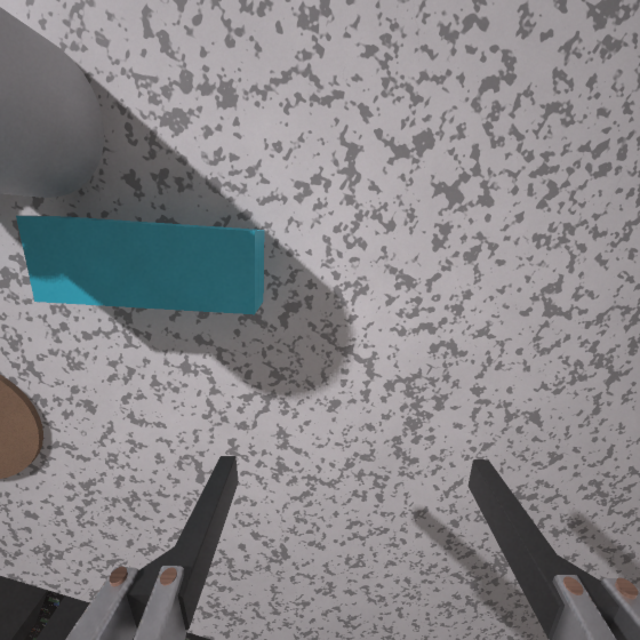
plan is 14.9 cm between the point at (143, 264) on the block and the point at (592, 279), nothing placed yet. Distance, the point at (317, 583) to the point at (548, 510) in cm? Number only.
21.1
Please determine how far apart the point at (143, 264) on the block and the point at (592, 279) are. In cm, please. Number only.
27.2
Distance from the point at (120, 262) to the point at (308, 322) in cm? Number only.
11.1
